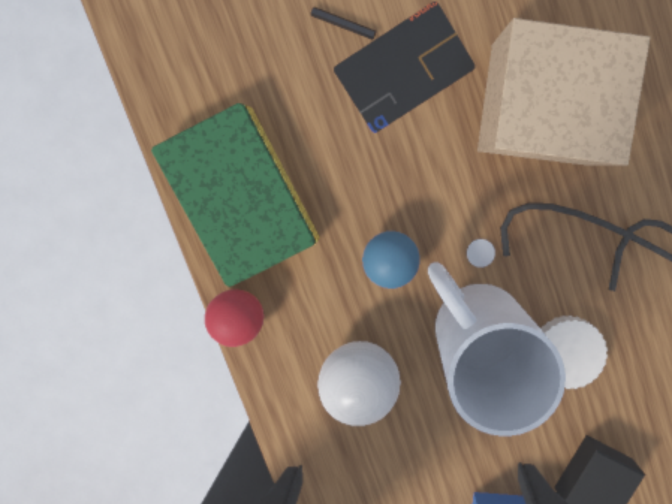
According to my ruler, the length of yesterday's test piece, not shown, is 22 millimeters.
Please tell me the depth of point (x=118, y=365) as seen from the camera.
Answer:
about 1360 millimeters
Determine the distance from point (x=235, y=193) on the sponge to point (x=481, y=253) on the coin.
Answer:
about 177 millimeters
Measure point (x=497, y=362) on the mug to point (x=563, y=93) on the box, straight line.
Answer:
about 200 millimeters
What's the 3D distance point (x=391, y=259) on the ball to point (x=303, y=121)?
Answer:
about 118 millimeters
